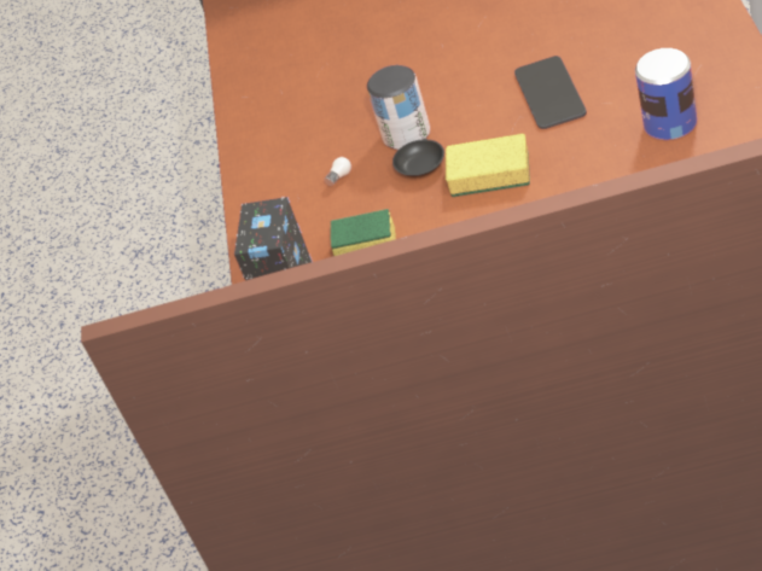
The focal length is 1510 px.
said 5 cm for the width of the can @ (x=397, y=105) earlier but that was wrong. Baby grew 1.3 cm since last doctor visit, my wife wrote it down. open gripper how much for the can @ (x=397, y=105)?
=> 7 cm, roughly.
